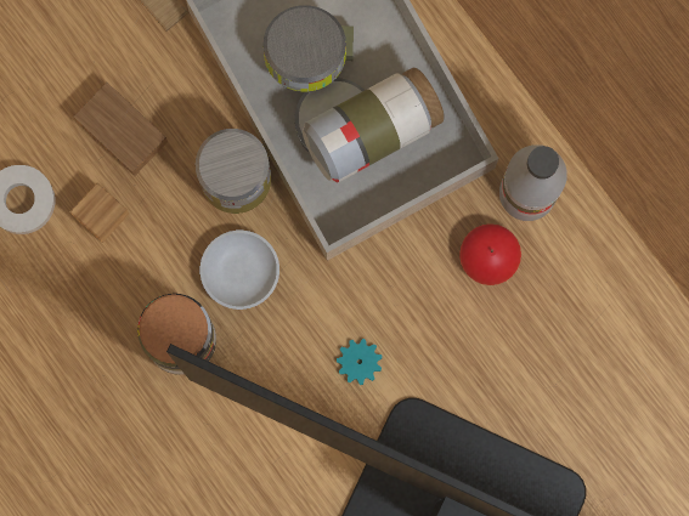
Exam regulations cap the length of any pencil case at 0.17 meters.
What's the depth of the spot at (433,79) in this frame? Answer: Estimated at 2.96 meters.
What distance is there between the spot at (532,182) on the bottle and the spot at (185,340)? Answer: Somewhere around 0.38 meters.
